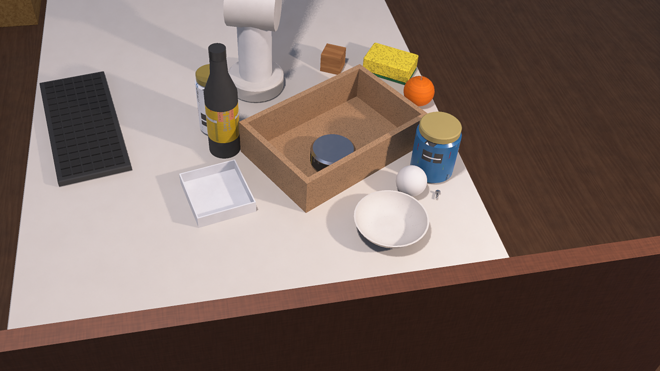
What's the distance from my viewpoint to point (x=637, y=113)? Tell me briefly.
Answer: The distance from the camera to point (x=637, y=113) is 9.4 feet.
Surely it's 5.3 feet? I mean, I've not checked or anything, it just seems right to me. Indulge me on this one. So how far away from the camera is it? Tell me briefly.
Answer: The z-distance from the camera to point (x=637, y=113) is 9.4 feet.
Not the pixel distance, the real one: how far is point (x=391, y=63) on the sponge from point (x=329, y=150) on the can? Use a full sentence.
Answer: Measured point to point, point (x=391, y=63) on the sponge and point (x=329, y=150) on the can are 1 foot apart.
